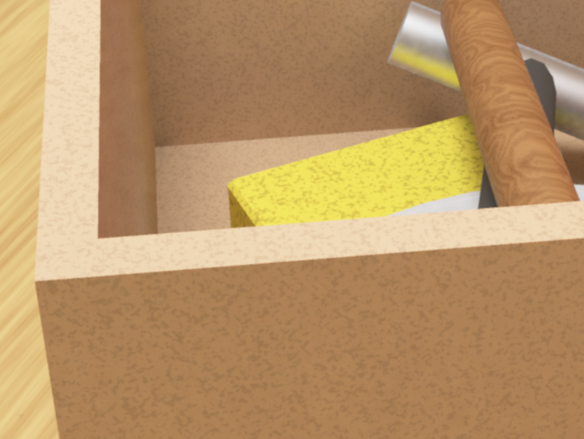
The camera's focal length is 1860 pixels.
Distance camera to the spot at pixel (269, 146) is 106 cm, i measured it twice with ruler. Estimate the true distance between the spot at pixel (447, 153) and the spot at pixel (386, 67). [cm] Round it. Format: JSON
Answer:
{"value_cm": 9}
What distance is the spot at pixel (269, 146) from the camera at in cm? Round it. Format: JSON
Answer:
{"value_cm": 106}
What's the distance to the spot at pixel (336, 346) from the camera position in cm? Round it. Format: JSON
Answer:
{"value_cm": 52}
